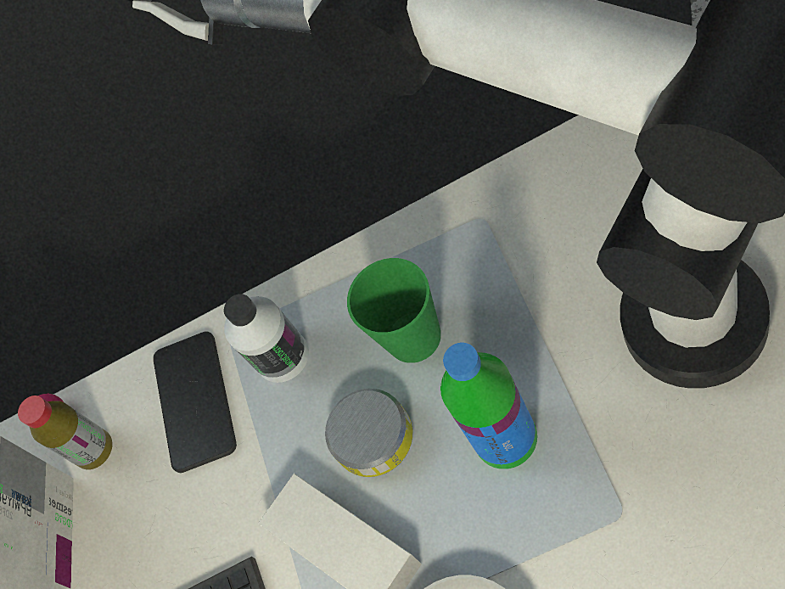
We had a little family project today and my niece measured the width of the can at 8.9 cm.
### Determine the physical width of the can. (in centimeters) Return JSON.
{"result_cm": 8.9}

